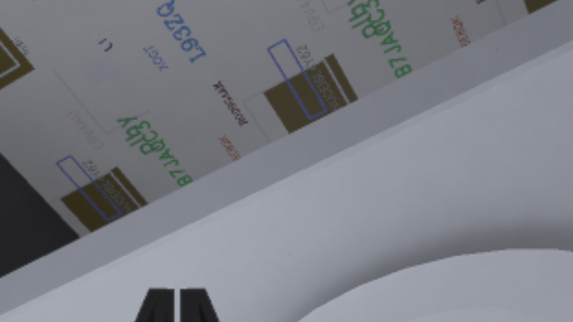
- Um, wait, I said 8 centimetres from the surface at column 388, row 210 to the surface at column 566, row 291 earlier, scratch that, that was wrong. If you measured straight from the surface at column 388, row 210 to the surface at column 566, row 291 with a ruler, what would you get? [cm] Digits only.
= 8.5
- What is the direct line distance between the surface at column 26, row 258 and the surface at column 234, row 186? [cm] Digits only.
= 74.6
